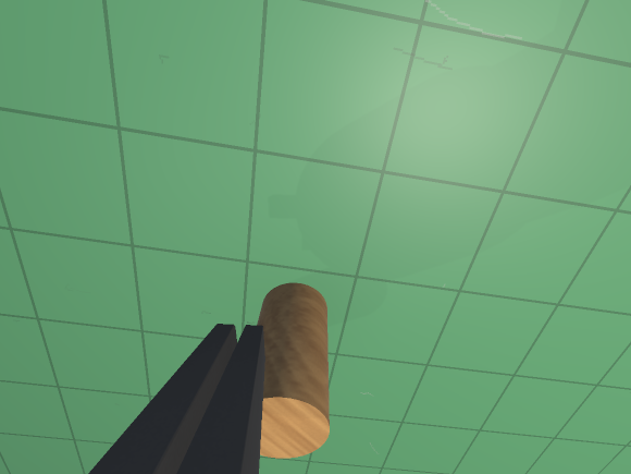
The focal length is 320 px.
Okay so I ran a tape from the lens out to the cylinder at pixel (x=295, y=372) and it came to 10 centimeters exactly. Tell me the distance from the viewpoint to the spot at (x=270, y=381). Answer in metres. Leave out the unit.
0.097

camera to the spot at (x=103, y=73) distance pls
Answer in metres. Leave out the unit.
0.104

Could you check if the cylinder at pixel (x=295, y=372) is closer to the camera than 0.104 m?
yes

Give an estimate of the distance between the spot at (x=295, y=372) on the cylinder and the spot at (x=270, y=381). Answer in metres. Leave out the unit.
0.008

